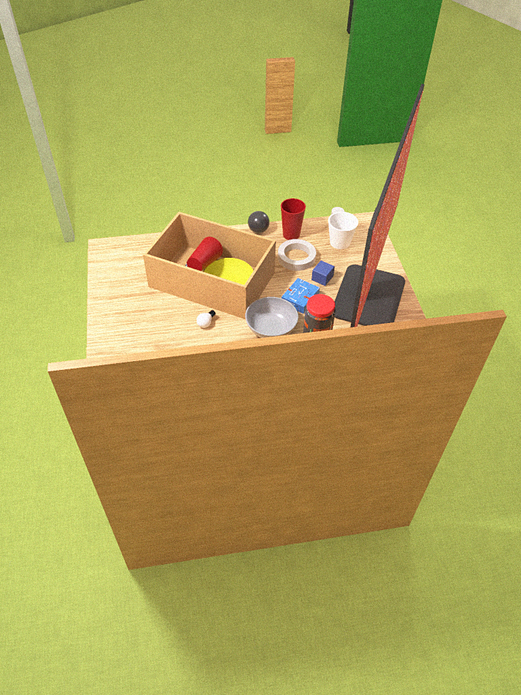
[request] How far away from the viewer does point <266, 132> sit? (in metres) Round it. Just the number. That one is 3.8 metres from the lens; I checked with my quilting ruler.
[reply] 3.8
